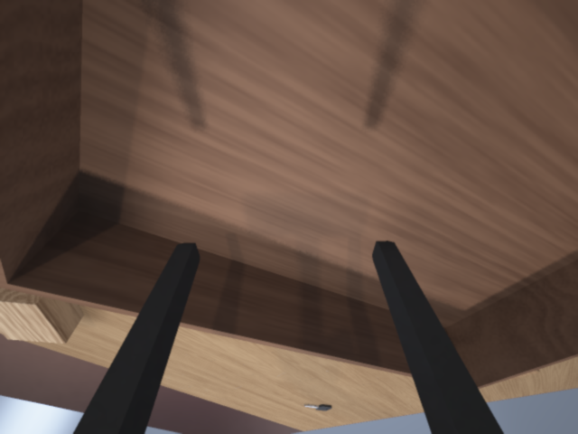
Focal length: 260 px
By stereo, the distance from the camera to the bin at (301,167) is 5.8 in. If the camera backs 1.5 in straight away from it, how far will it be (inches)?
Going by the figure you gave, it's 7.3 in.

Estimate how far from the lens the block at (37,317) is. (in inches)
8 in.

